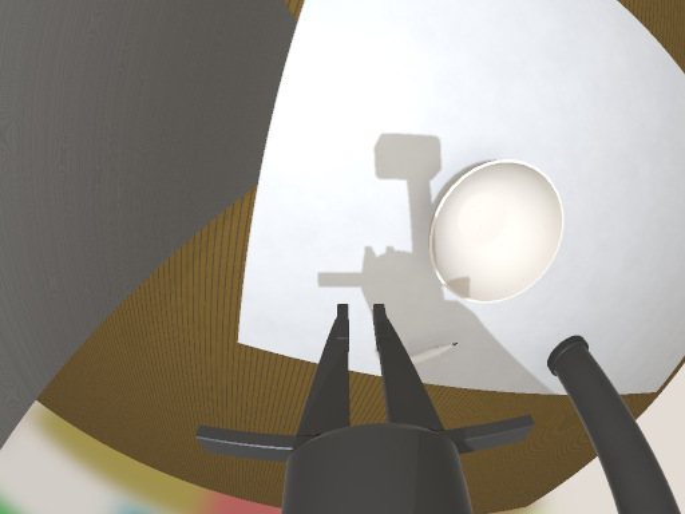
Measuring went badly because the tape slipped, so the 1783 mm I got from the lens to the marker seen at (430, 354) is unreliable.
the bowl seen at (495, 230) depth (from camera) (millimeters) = 352
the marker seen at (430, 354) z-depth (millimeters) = 431
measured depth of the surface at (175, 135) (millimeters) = 495
